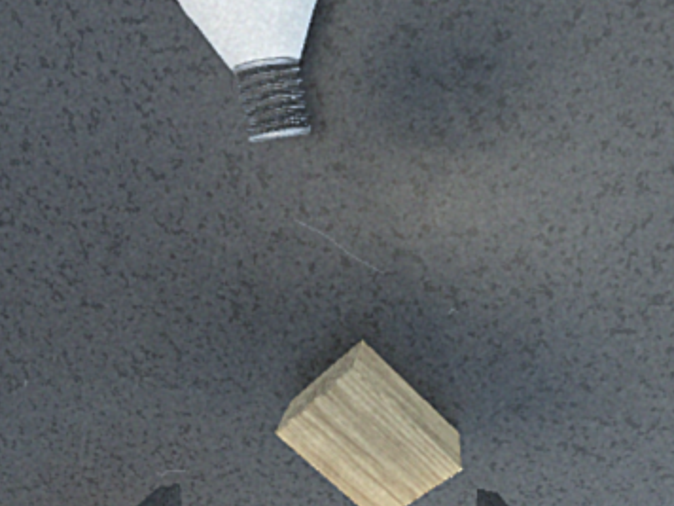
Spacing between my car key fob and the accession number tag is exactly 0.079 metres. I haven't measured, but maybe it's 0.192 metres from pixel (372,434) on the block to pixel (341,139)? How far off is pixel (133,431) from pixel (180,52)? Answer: 0.143 metres
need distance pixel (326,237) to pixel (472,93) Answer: 0.059 metres
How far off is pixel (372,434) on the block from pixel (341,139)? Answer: 0.092 metres
